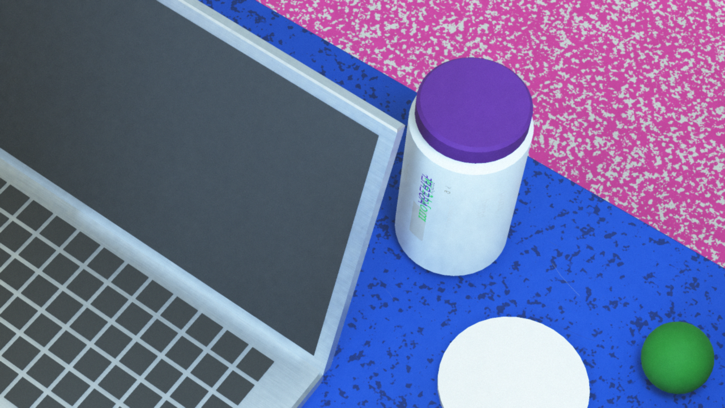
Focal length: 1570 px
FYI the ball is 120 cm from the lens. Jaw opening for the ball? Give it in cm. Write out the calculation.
Depth = 120.0 cm (your figure)
Edges: (641, 357), (713, 357)
Apparent size = 713 − 641 = 72 px
True size = depth × apparent size ÷ focal length = 120.0 × 72 ÷ 1570 = 5.5 cm
